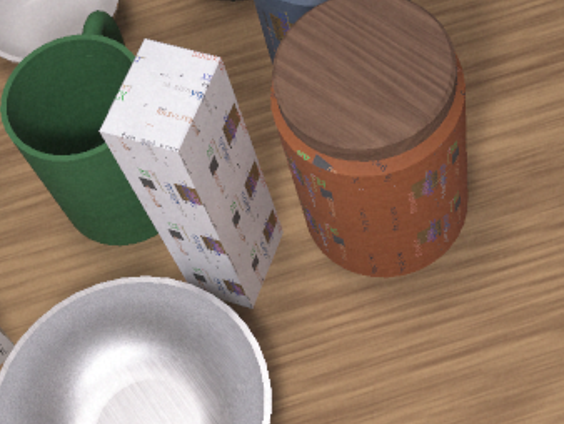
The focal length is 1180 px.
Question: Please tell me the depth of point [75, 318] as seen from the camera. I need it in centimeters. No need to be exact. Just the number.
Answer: 60

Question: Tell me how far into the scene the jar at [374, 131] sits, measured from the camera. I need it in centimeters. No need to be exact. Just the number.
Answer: 50

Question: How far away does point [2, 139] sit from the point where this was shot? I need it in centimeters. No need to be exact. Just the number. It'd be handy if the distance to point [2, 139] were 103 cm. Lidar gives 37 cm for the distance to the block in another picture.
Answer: 69

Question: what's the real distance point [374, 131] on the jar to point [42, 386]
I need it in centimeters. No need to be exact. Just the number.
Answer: 23

